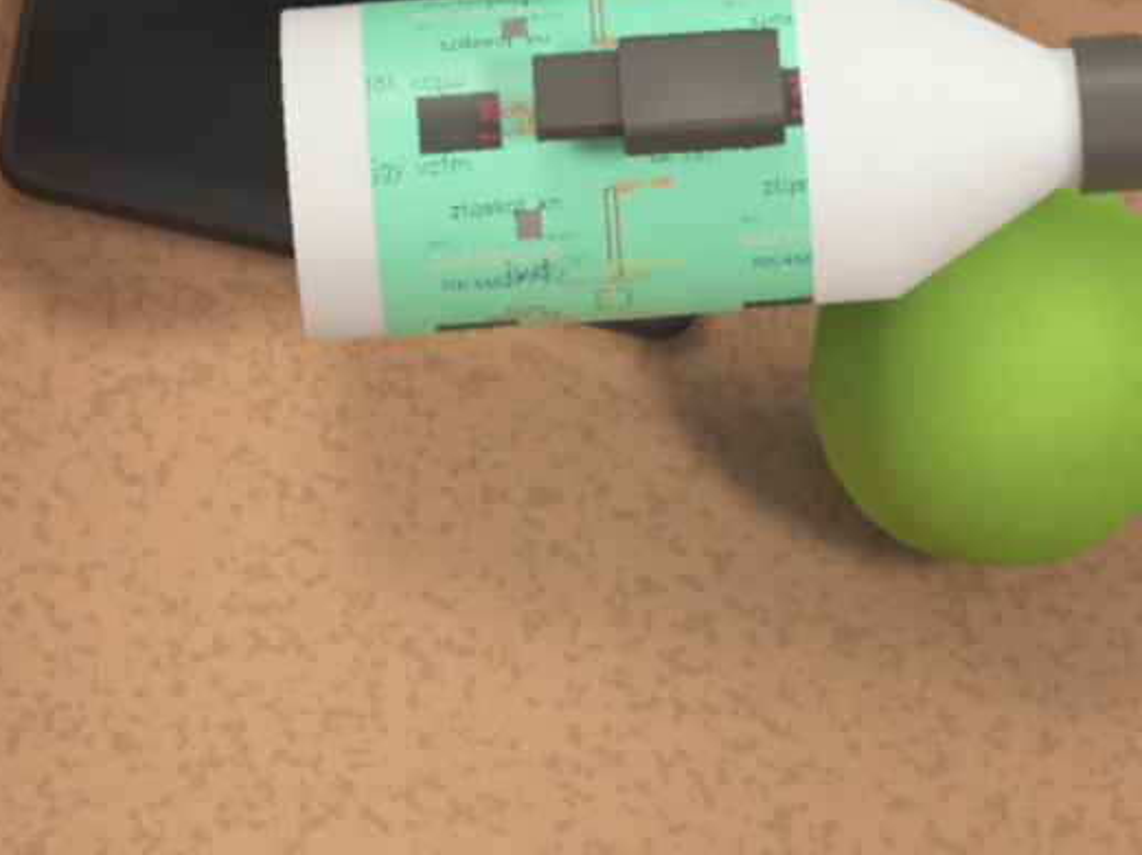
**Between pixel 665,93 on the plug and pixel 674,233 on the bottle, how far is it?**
0.03 m.

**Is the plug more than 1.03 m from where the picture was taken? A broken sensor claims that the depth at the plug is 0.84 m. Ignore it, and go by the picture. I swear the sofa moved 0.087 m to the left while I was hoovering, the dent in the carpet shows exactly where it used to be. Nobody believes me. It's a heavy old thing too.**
Yes.

